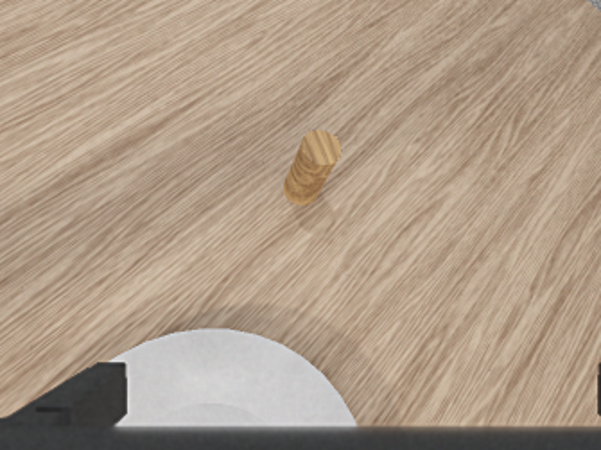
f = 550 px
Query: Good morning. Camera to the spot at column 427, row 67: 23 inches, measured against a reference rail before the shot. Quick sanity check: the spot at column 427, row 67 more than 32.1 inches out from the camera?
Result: nope
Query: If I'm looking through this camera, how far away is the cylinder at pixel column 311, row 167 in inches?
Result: 16.7
